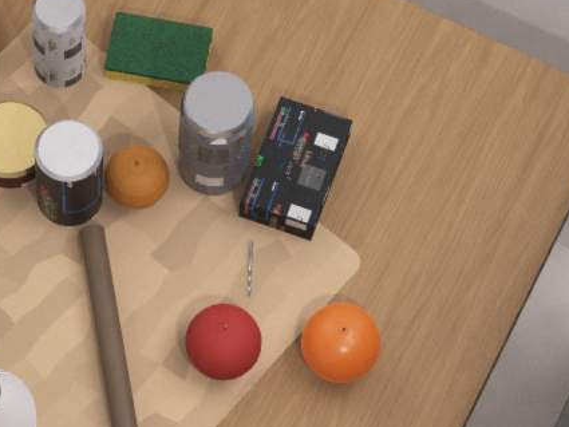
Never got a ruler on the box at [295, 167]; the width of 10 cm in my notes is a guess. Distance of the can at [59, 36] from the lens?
The camera is separated from the can at [59, 36] by 267 cm.
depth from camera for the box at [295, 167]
The box at [295, 167] is at a depth of 270 cm.
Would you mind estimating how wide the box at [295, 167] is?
The physical width of the box at [295, 167] comes out to 8 cm.
